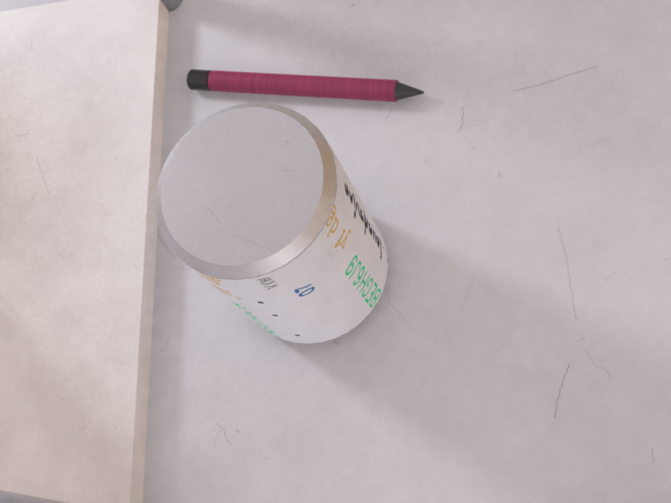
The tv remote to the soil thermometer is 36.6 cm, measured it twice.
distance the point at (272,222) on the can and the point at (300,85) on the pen Around 15.3 cm, point to point.
